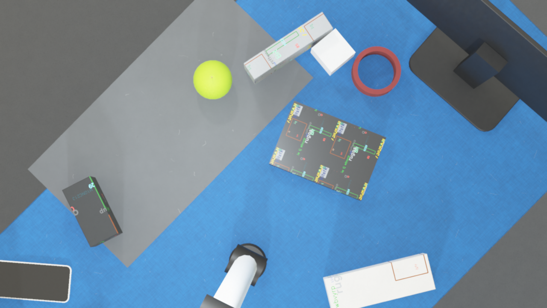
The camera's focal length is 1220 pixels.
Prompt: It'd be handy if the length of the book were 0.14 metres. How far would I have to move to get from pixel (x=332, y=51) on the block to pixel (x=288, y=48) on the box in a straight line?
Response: Approximately 0.09 metres.

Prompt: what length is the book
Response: Approximately 0.2 metres.

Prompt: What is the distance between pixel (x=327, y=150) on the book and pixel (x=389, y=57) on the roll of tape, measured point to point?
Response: Approximately 0.22 metres.

